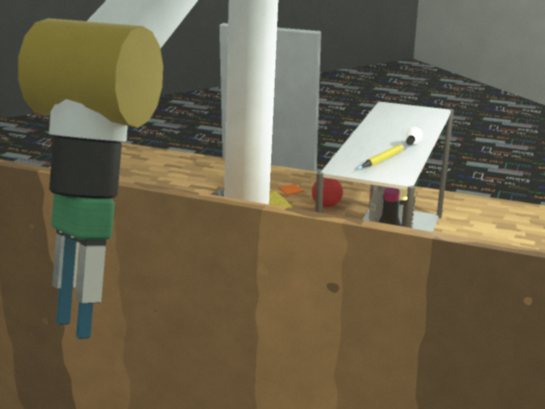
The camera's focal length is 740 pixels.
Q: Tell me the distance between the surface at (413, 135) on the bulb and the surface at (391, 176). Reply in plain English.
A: Straight-line distance, the surface at (413, 135) on the bulb to the surface at (391, 176): 16.9 cm.
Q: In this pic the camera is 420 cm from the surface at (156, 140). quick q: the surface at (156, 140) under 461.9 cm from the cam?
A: Yes.
